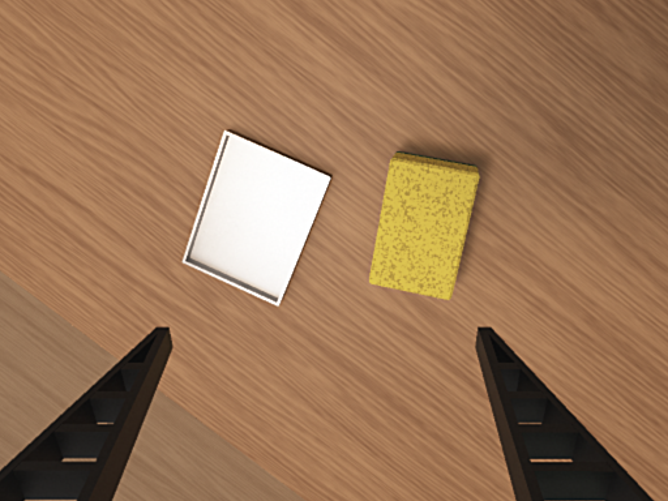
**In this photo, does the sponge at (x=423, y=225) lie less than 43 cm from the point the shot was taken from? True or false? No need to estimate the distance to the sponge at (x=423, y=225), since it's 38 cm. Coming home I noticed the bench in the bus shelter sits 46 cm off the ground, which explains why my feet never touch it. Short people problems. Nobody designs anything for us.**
true

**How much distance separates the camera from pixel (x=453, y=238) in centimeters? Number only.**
37.9

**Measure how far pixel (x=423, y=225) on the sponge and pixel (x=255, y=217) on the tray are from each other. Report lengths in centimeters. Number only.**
12.7

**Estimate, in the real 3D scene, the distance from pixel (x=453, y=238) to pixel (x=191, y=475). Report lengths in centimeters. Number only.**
103.6

